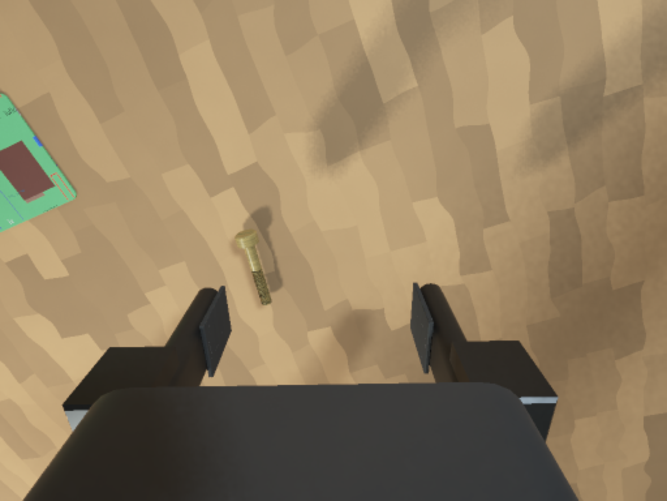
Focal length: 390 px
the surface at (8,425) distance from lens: 270 mm
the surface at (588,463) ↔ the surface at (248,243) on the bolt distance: 292 mm
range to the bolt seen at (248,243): 198 mm
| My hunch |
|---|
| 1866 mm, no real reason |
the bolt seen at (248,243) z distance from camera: 198 mm
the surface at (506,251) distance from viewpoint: 212 mm
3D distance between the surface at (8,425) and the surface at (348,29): 332 mm
